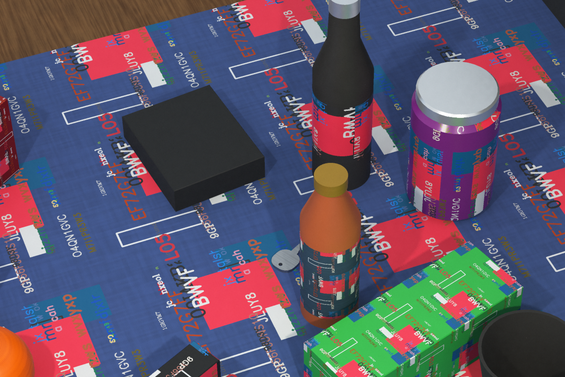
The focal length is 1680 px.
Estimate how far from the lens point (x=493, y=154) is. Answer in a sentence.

It's 1.6 meters away.

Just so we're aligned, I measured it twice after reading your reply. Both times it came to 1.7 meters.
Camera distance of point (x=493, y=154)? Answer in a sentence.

That's 1.7 meters.

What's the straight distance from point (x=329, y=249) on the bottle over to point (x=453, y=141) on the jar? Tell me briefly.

0.2 meters

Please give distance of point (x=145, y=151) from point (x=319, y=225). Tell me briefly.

0.3 meters

